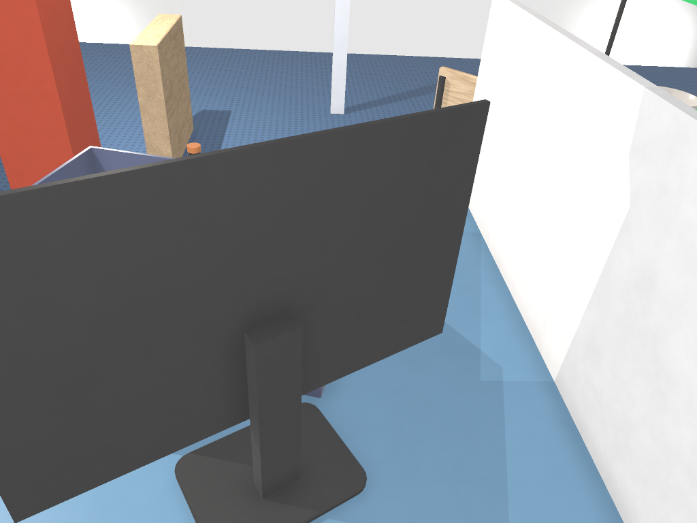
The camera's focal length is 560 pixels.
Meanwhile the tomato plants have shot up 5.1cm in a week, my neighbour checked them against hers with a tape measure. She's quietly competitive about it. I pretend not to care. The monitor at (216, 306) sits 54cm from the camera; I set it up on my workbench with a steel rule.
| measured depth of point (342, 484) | 73.8cm |
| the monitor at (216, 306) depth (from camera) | 54cm |
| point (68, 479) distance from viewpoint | 54.8cm |
